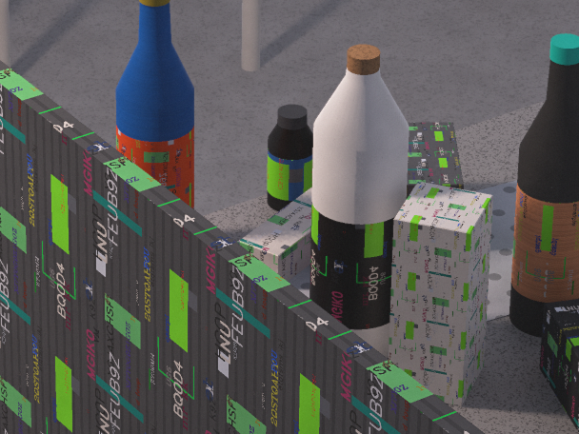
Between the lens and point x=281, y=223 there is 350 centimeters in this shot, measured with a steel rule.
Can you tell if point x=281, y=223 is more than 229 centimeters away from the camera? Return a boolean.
true
